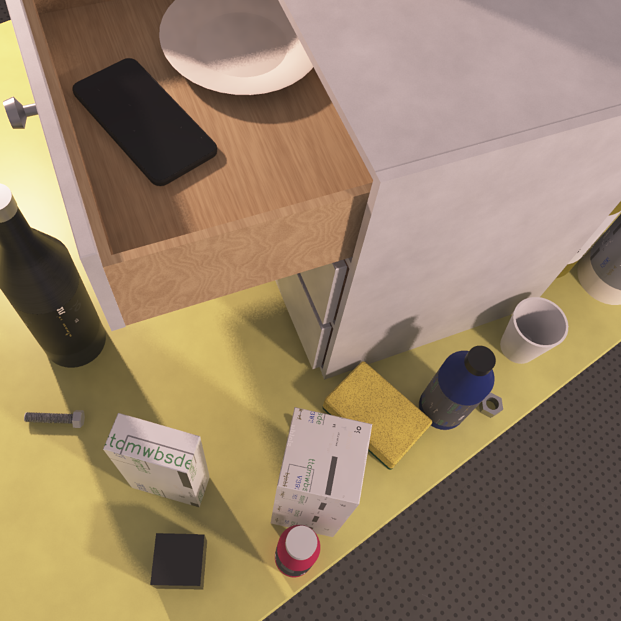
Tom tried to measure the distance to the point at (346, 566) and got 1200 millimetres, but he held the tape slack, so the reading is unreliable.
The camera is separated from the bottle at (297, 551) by 632 millimetres.
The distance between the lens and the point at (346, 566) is 1628 millimetres.
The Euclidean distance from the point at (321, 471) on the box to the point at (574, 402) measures 1485 millimetres.
